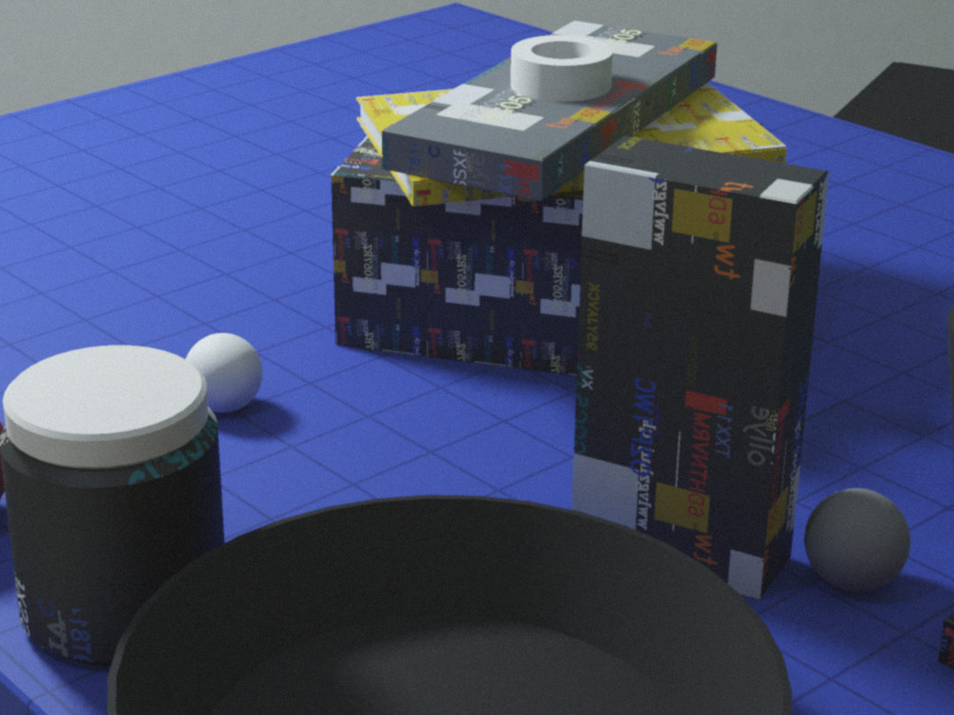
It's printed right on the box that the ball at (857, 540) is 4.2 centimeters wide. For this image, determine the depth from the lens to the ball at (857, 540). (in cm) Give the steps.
Real span = 4.2 cm (your figure)
Edges: (819, 502), (894, 577)
Span in pixels = sqrt((894 - 819)**2 + (577 - 502)**2) = 106 px
Focal length ~ 1870 px
Depth = focal length * real span / span in pixels = 1870 * 4.2 / 106 = 74.1 cm
